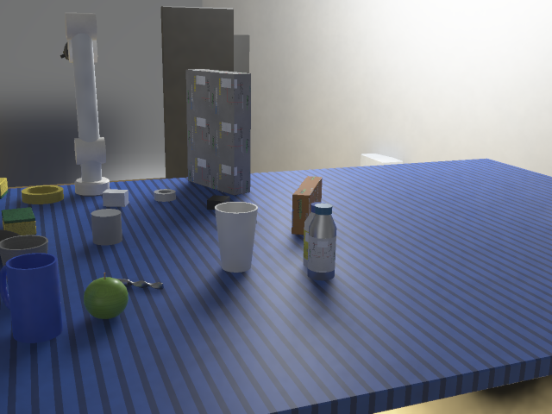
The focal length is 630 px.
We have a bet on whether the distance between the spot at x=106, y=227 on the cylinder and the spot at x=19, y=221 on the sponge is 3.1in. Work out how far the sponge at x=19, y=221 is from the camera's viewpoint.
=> 50.9in
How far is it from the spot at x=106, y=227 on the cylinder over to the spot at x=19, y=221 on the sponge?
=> 7.6in
